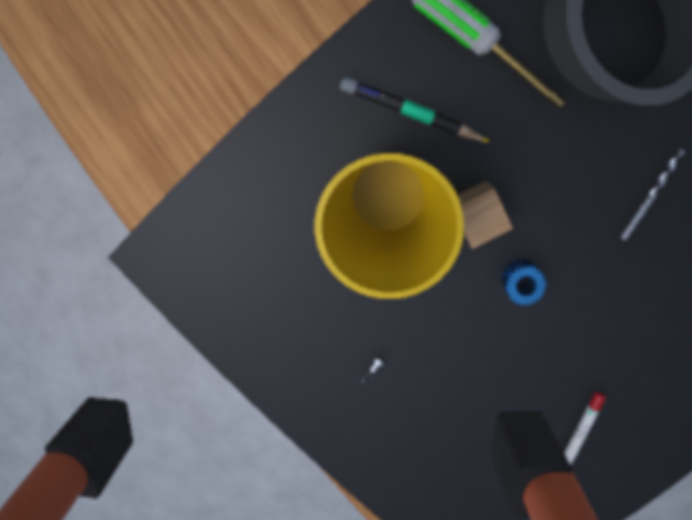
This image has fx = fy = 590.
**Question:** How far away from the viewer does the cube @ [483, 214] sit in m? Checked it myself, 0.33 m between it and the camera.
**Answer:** 0.33 m

